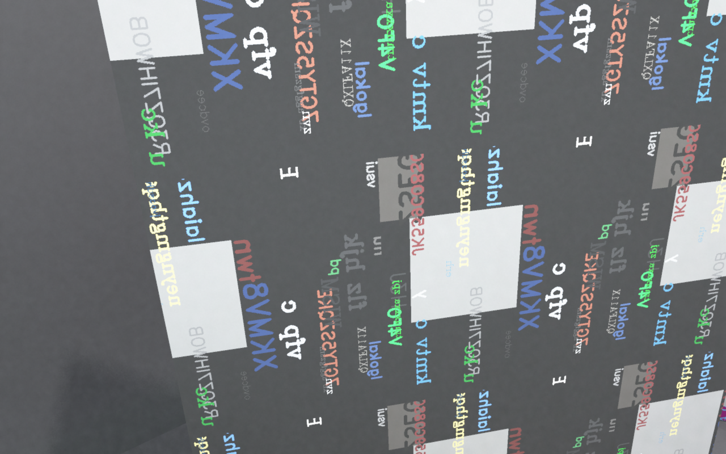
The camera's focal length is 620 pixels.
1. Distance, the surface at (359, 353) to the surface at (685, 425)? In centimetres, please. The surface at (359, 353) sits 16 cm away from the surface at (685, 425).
16 cm
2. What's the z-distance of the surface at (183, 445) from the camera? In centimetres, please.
around 38.5 cm
